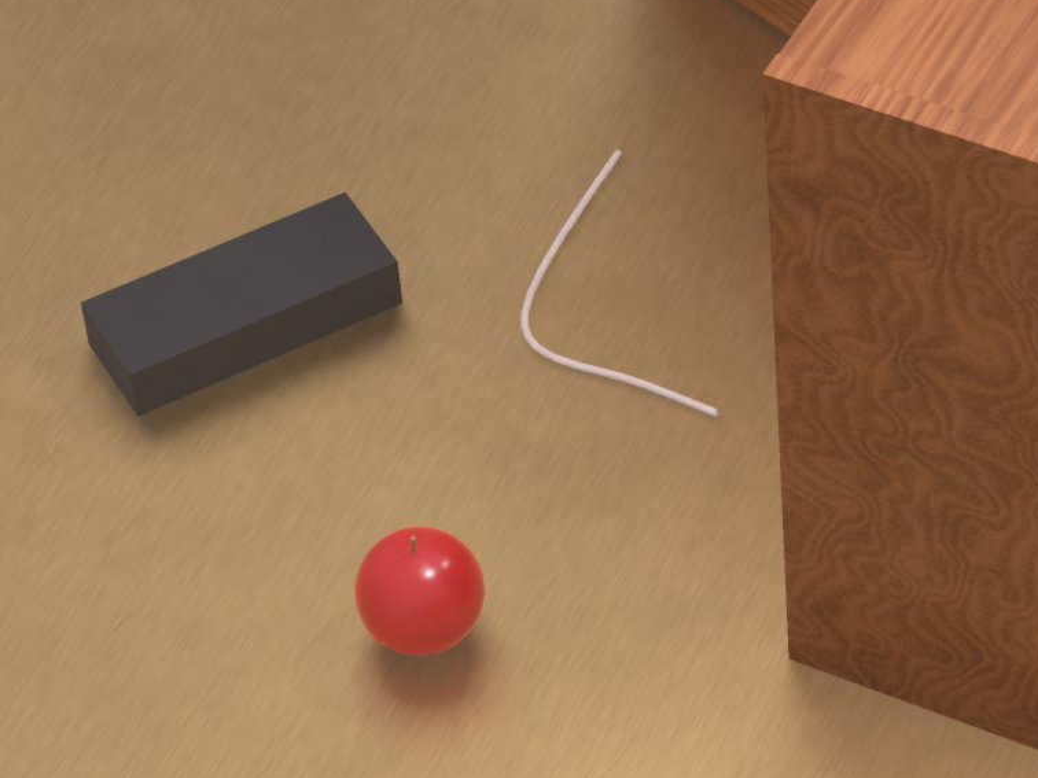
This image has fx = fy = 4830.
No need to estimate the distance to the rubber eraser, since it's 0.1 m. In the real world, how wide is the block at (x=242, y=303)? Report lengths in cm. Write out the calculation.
Distance ≈ 257.6 cm
Endpoints: (218, 245), (267, 359)
Size in the image = √((267 − 218)² + (359 − 245)²) = 124 px
Actual size = distance × size in the image ÷ focal length = 257.6 × 124 ÷ 4830 = 6.6 cm
